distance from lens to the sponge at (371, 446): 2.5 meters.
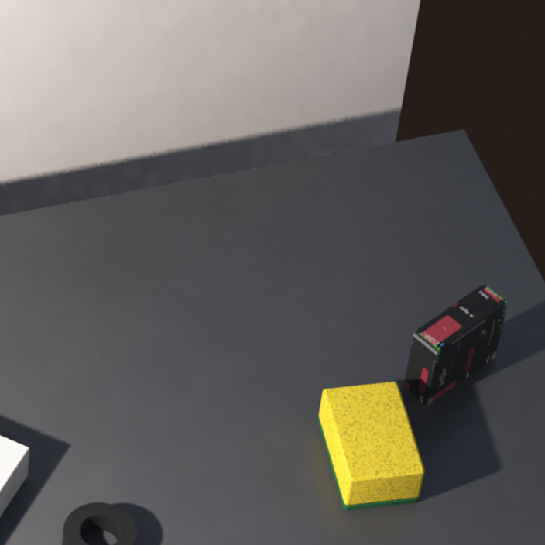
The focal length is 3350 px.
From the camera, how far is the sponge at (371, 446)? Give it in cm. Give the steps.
Distance ≈ 250.0 cm, as given
There's nothing to calculate: the depth is 250.0 cm.
